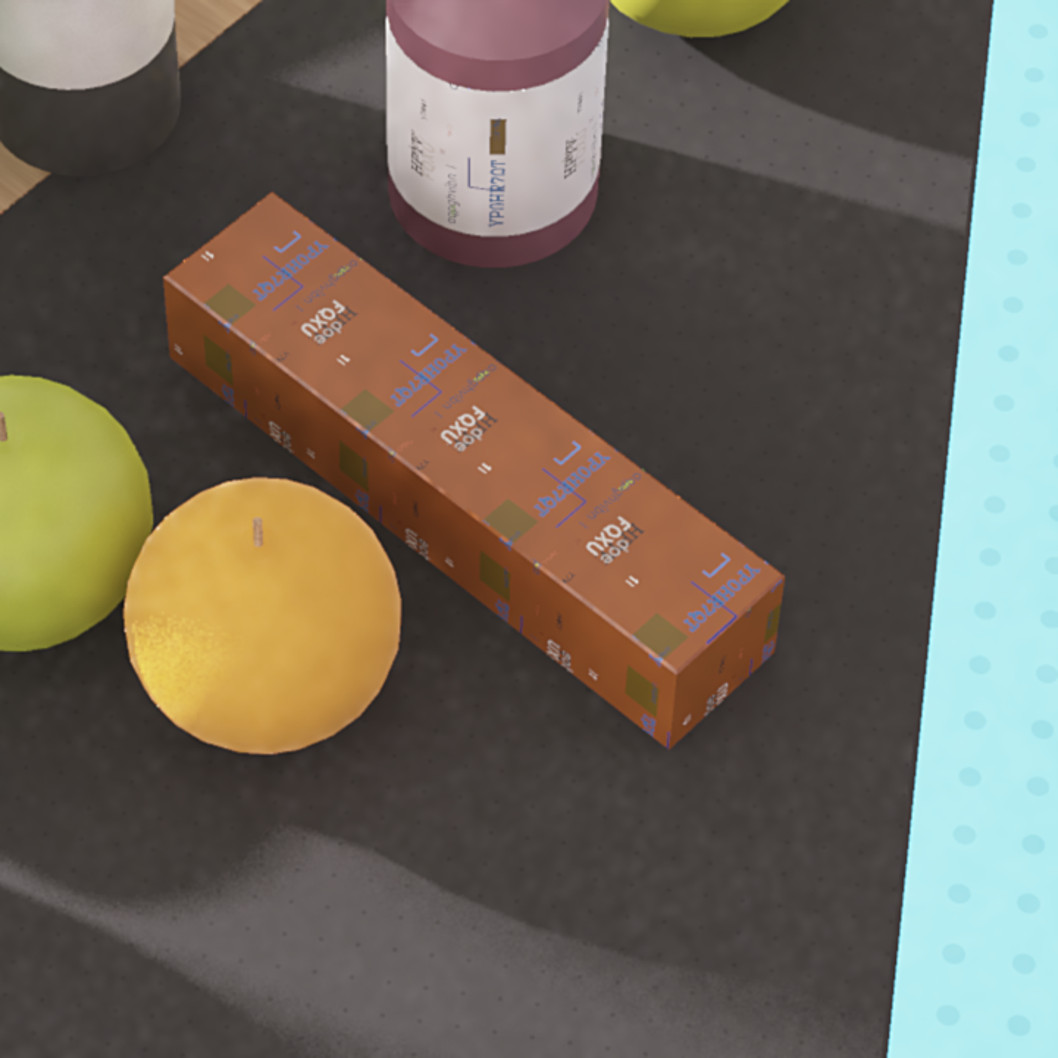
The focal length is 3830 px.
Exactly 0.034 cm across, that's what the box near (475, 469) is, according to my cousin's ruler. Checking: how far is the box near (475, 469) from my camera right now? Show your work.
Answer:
0.034 cm can't be right, so I'll go by the picture.
Physical size ≈ 5.8 cm
Endpoints: (406, 543), (530, 386)
Size in the image = √((530 − 406)² + (543 − 386)²) = 200 px
Depth = focal length × physical size / size in the image = 3830 × 5.8 / 200 = 111.1 cm
